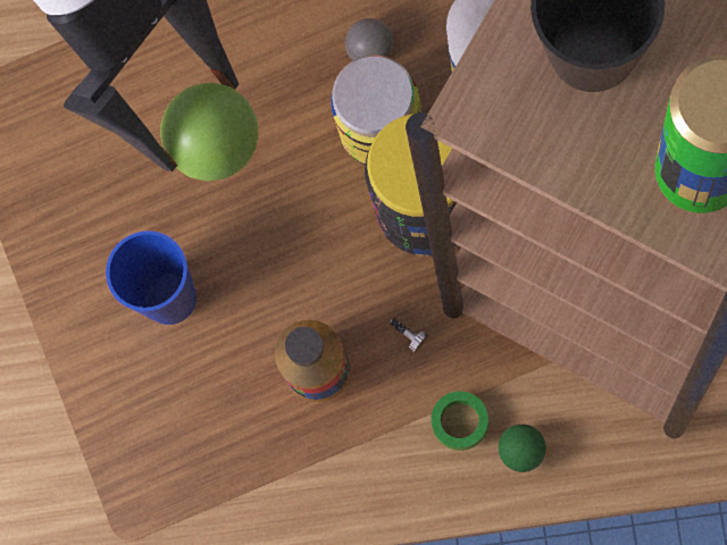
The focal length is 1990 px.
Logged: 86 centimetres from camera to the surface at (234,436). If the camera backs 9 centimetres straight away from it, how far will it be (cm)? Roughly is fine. 95 centimetres
